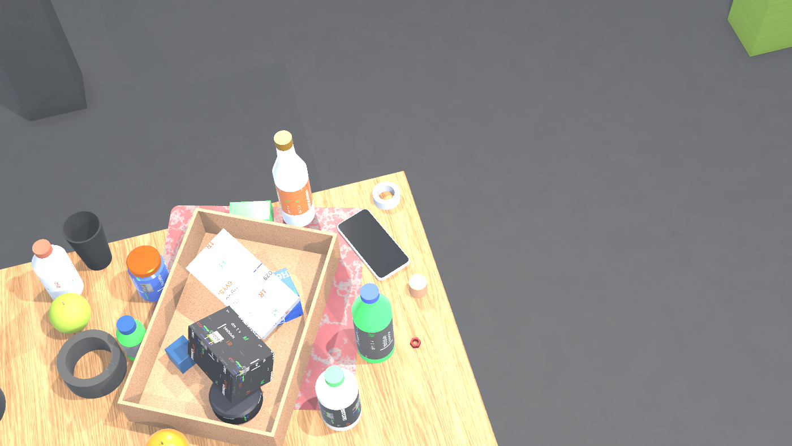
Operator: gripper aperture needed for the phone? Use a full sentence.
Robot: The span of the phone from edge to edge is 0.07 m.
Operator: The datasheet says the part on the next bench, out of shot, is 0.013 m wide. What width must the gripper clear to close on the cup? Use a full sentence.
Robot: The width of the cup is 0.06 m.
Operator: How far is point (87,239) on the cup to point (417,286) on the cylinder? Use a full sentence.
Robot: A string stretched from point (87,239) on the cup to point (417,286) on the cylinder would measure 0.6 m.
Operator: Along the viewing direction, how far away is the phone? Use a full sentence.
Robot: The camera is separated from the phone by 1.91 m.
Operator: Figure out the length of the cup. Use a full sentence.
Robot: Along its longest axis, the cup measures 0.11 m.
